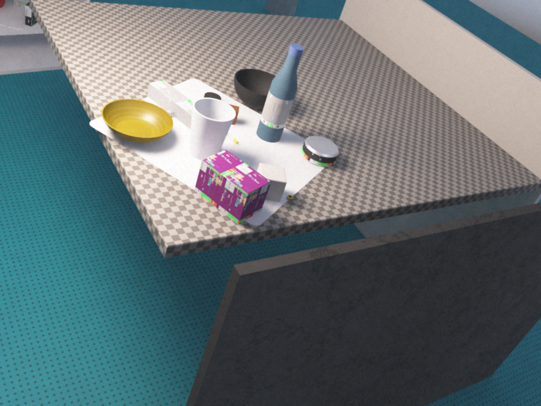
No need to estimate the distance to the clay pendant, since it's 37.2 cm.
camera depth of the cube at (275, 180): 115.1 cm
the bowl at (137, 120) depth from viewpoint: 126.7 cm
